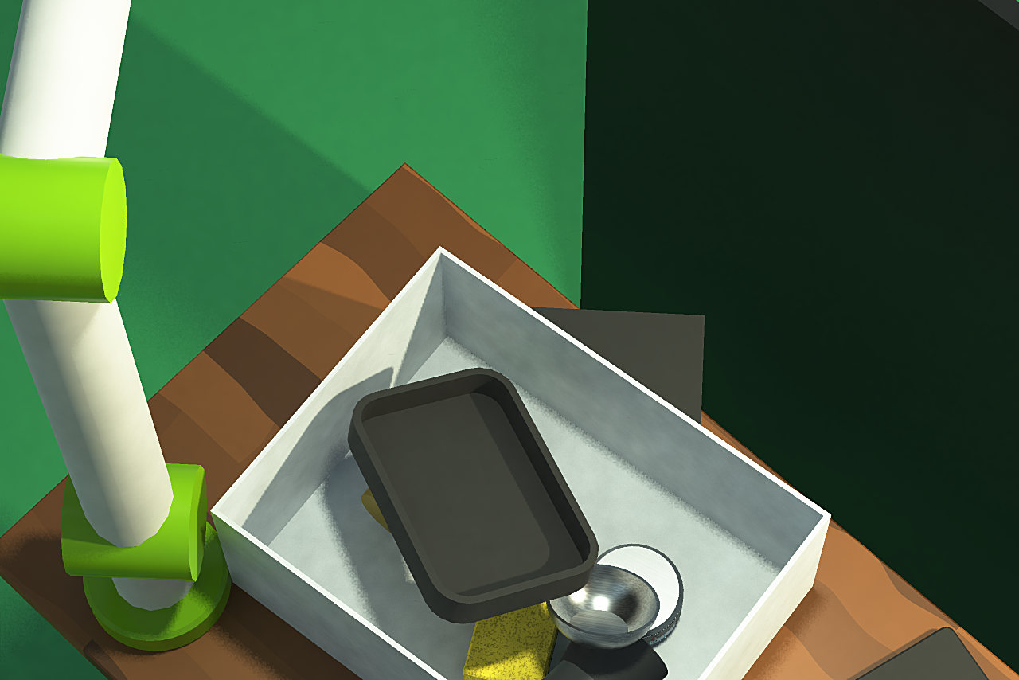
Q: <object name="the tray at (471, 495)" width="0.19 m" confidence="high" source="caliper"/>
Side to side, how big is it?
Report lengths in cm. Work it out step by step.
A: Real size = 19.0 cm, as given
Answer: 19.0 cm
